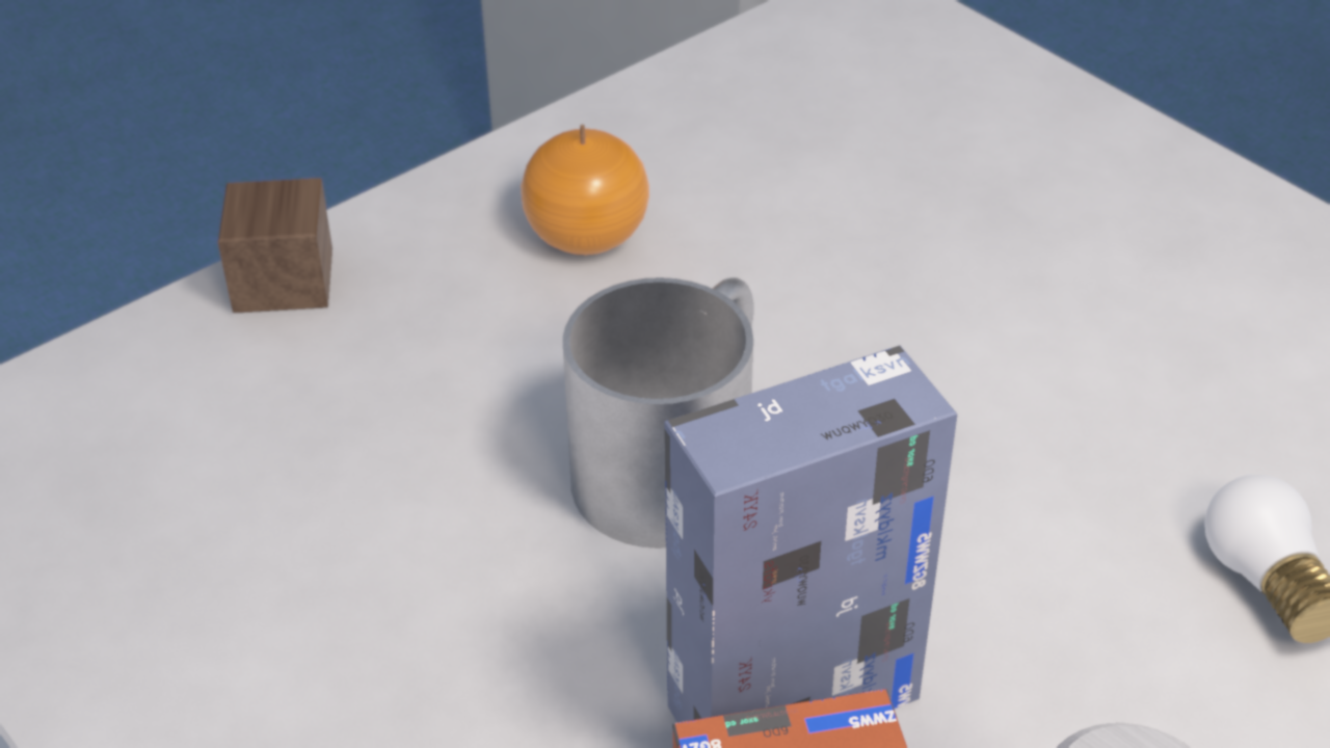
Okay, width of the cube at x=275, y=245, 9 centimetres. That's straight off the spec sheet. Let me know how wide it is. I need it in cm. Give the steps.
True size = 9.0 cm (your figure)
Answer: 9.0 cm
